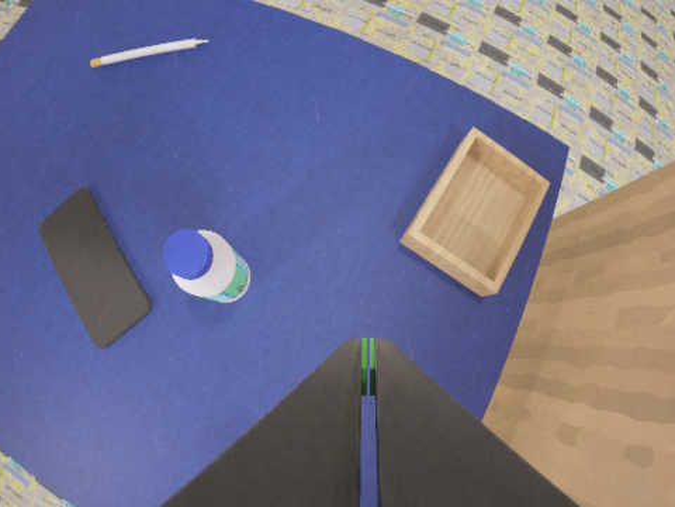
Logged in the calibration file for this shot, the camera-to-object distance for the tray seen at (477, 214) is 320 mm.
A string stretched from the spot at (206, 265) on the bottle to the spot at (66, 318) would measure 187 mm.
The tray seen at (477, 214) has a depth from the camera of 320 mm.
